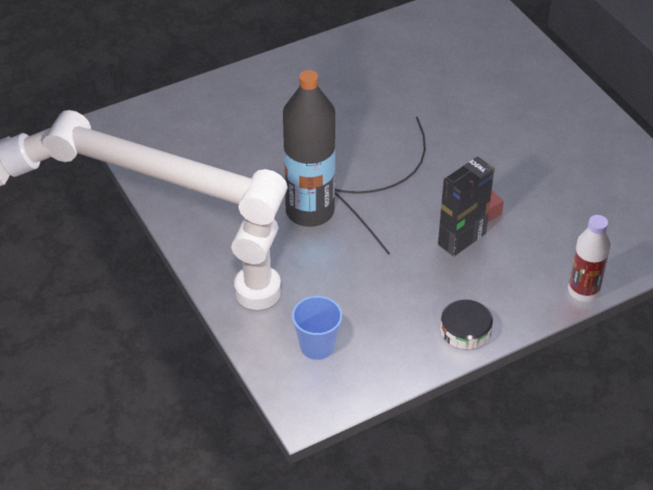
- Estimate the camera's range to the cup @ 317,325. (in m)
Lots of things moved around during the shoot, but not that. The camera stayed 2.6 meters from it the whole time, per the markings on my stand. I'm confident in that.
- 2.6 meters
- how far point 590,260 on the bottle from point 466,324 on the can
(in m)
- About 0.26 meters
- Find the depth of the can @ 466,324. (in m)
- About 2.58 meters
